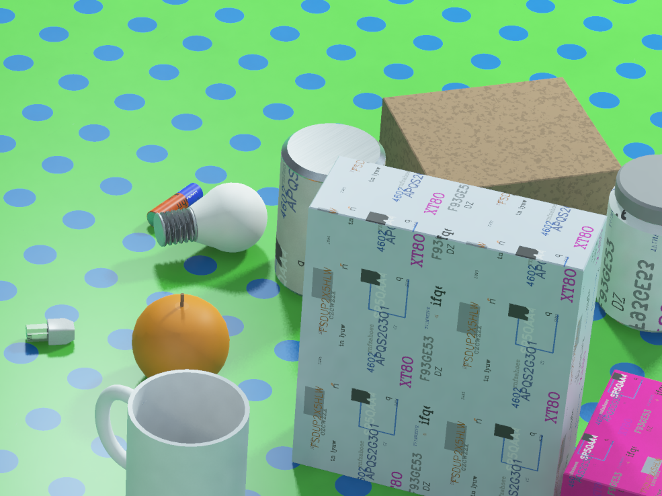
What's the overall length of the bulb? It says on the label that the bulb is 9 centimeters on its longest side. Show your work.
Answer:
Real span ≈ 9.0 cm, as given
Answer: 9.0 cm
